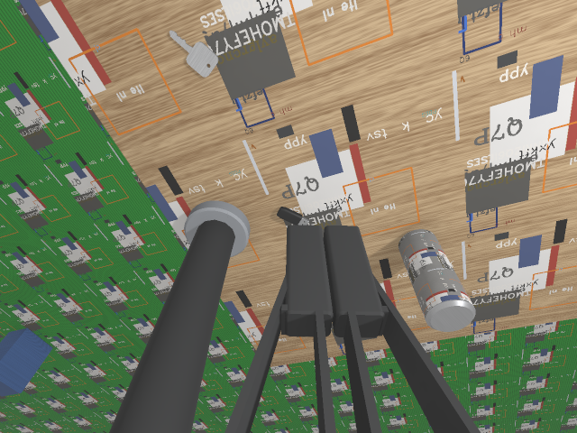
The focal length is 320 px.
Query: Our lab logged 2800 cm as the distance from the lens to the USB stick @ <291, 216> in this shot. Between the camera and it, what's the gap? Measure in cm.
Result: 2800 cm can't be right. It looks like about 43.5 cm.
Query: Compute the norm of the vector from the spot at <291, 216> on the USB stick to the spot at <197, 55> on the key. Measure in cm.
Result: 21.9 cm
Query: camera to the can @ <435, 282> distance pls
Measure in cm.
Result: 36.8 cm
